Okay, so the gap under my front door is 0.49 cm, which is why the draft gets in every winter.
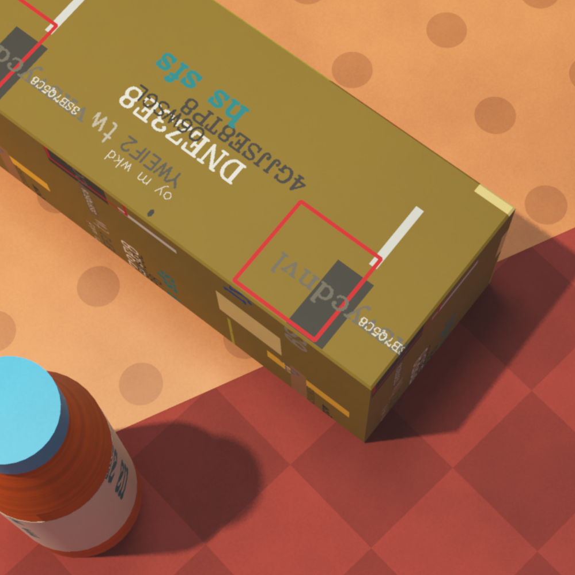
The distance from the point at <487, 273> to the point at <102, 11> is 16 cm.
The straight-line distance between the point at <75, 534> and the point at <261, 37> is 18 cm.
